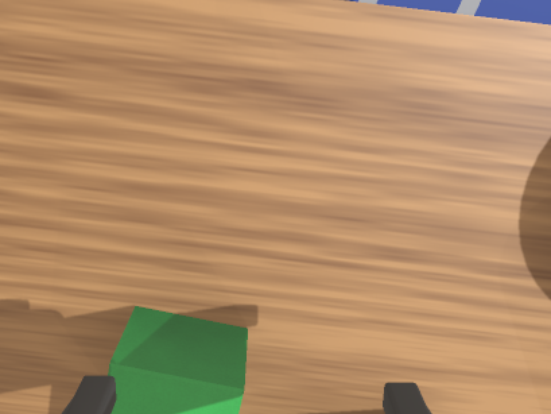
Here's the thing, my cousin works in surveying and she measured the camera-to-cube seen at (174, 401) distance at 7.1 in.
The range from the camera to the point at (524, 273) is 8.4 in.
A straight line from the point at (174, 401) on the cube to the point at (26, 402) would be 3.1 in long.
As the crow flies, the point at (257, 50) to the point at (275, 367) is 4.3 in.
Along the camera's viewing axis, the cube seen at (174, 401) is 7.1 in out.
